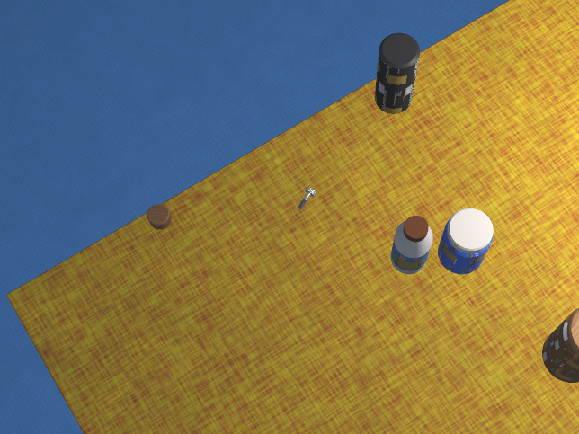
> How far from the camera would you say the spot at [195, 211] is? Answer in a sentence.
In camera coordinates, the spot at [195, 211] has a depth of 126.4 centimetres.
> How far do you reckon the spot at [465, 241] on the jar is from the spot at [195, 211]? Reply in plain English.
Straight-line distance, the spot at [465, 241] on the jar to the spot at [195, 211]: 37.3 centimetres.
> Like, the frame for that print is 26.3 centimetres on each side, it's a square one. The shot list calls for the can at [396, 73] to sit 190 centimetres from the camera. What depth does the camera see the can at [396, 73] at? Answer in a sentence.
The can at [396, 73] sits 119.3 centimetres from the camera.
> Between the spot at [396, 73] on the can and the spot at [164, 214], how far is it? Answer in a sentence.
The vector from the spot at [396, 73] on the can to the spot at [164, 214] has a length of 36.1 centimetres.
